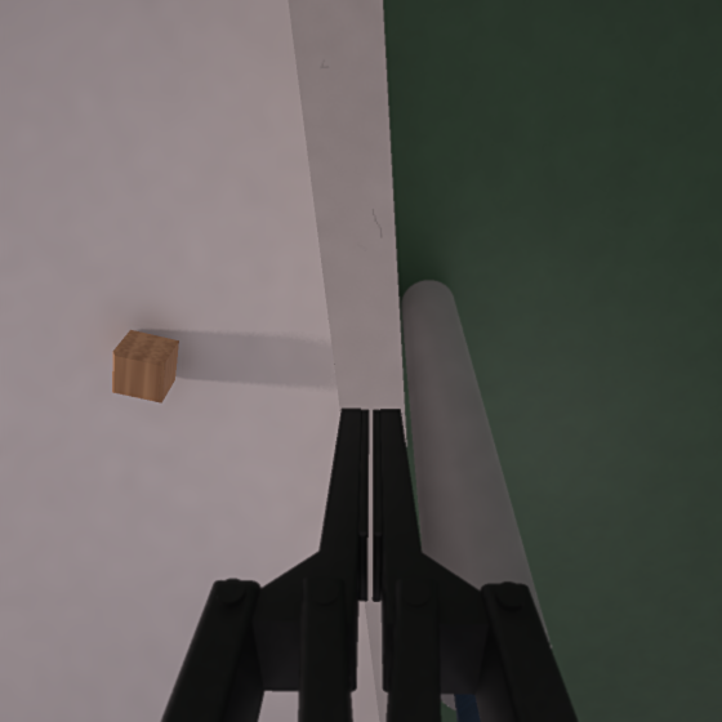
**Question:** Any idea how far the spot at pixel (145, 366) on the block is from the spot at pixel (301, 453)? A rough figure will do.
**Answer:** About 0.1 metres apart.

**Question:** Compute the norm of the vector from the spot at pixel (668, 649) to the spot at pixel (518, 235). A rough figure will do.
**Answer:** roughly 1.21 metres

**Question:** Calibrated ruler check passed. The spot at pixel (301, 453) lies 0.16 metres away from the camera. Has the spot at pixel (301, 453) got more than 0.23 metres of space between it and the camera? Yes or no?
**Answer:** no

